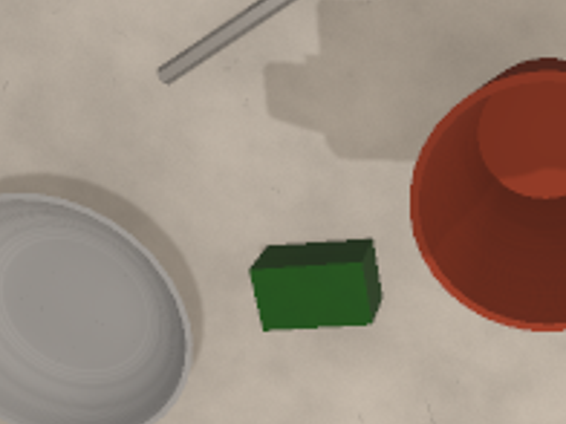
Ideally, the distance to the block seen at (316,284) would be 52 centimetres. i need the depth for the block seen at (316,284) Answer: 35 centimetres.
